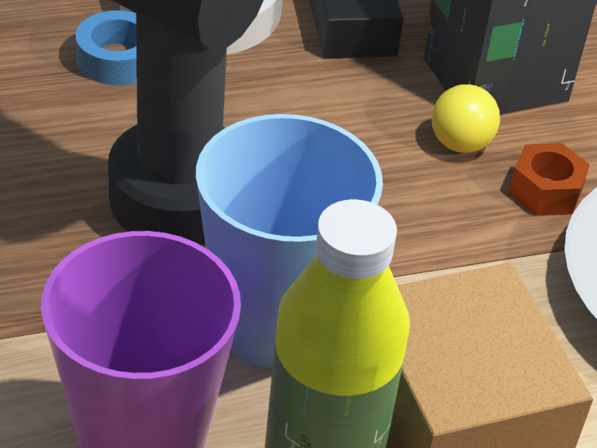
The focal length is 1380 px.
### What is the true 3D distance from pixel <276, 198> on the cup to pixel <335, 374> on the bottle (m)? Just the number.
0.172

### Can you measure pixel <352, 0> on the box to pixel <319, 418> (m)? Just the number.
0.376

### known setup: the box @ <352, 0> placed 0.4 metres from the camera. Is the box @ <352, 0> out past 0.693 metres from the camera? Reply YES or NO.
NO

